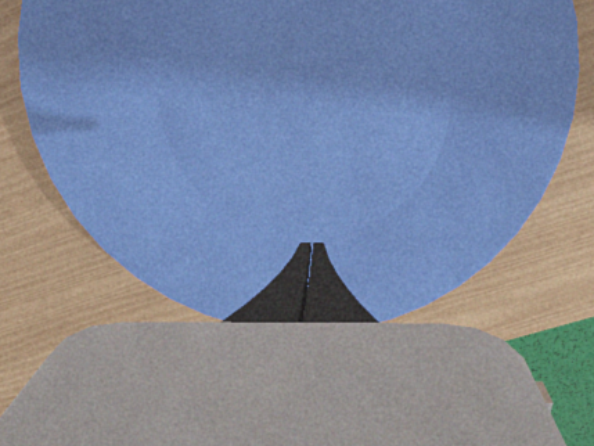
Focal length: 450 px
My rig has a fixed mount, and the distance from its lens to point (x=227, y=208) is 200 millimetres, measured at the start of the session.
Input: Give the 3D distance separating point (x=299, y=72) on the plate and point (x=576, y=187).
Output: About 132 millimetres
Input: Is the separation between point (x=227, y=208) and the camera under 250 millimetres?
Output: Yes
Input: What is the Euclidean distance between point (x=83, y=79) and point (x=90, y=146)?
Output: About 25 millimetres
